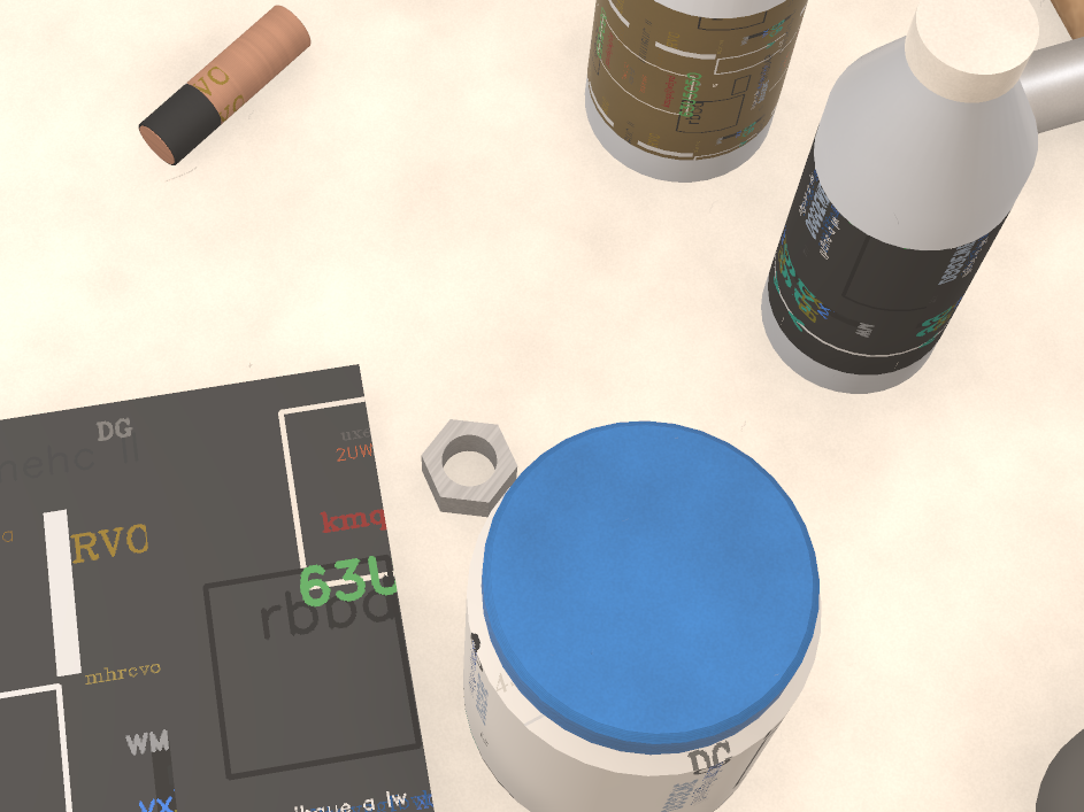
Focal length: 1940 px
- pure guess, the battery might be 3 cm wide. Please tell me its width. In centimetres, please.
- about 2 cm
